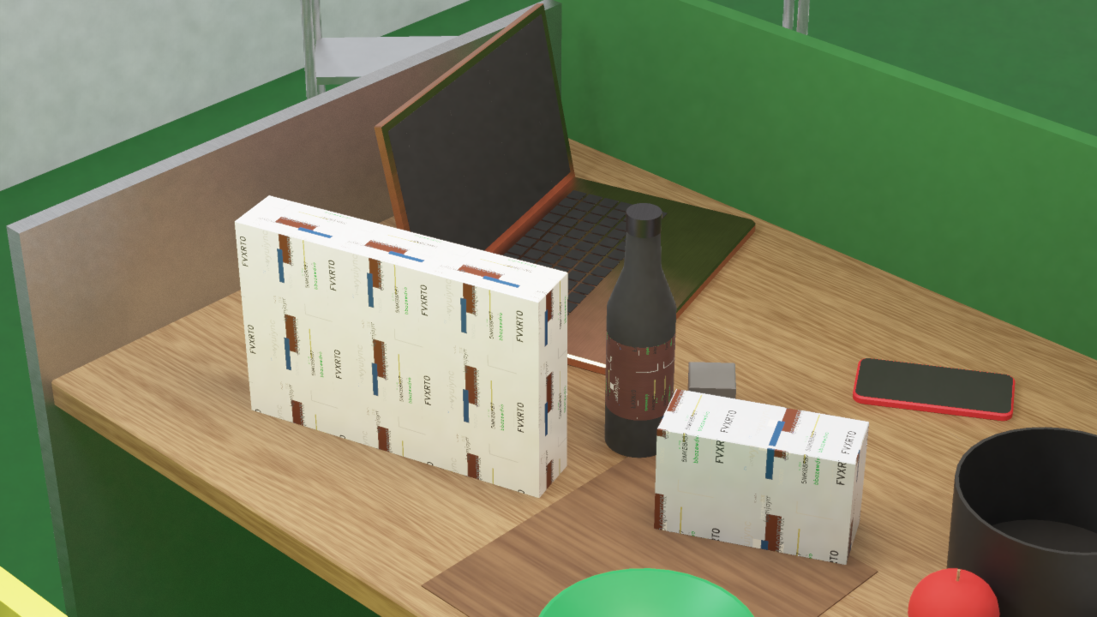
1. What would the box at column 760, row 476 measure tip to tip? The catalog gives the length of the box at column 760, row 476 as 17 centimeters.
17 centimeters
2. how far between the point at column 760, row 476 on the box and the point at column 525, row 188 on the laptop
59 centimeters
